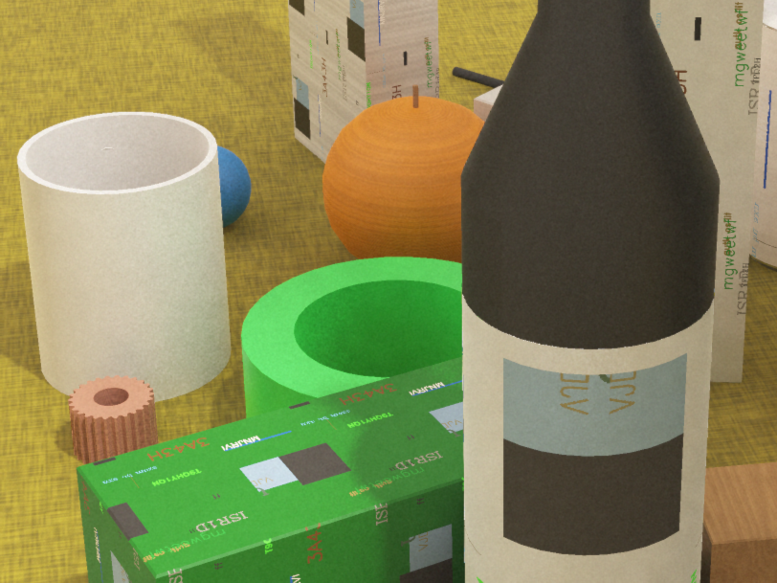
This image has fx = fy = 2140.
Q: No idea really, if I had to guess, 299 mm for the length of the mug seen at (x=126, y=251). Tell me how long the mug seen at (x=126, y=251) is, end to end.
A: 112 mm.
